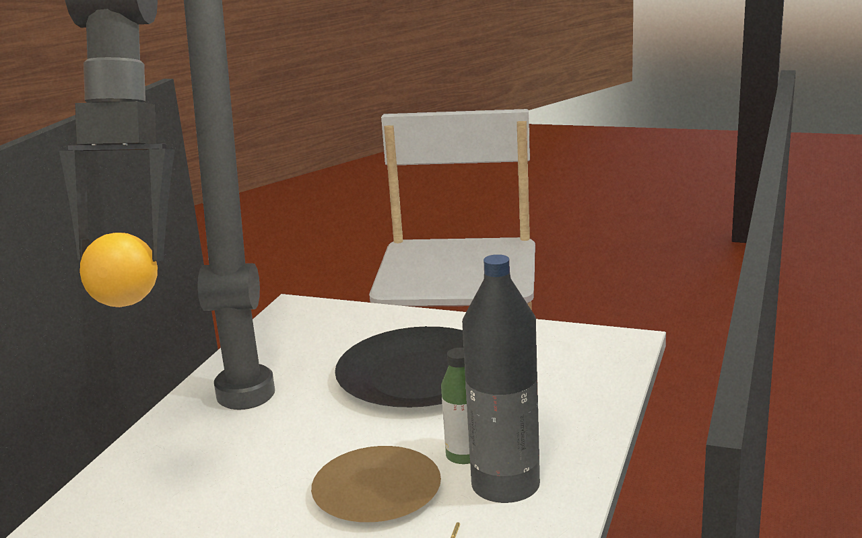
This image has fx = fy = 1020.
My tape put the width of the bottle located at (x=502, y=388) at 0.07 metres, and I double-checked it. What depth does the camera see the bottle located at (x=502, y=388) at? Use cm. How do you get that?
True span = 7.0 cm (given)
Edges: (465, 379), (536, 377)
Span in the image = √((536 - 465)² + (379 - 377)²) = 71 px
Depth = focal length · true span / span in the image = 1020 · 7.0 / 71 = 100.6 cm
